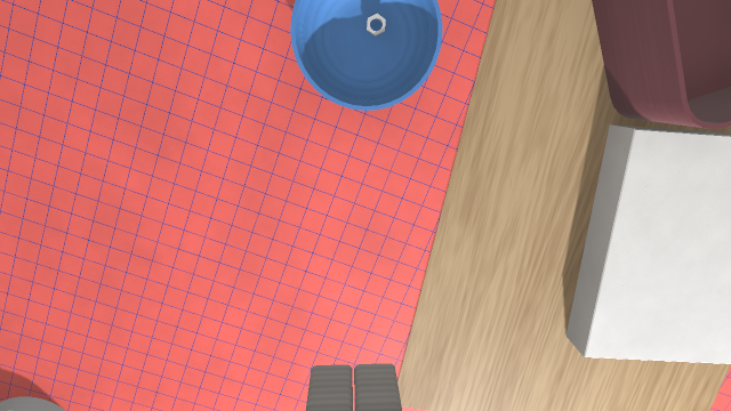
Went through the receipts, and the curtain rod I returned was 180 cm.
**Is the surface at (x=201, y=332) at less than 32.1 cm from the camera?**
no

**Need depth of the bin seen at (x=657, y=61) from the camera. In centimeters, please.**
Roughly 28.5 cm.

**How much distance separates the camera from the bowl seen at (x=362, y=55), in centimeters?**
Depth: 33.4 cm.

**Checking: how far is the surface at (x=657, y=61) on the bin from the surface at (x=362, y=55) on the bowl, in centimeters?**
Somewhere around 19.1 cm.

